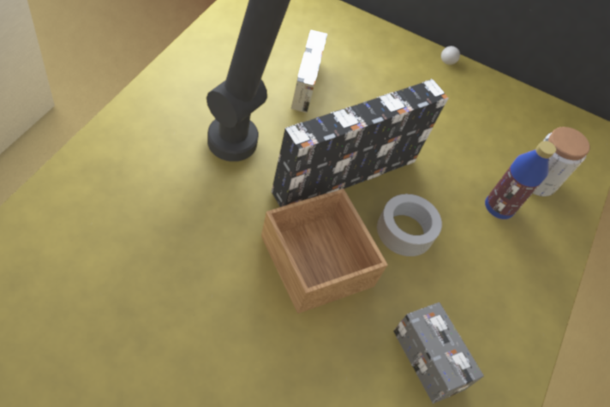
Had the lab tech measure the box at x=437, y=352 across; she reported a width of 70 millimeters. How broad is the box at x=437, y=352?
70 millimeters
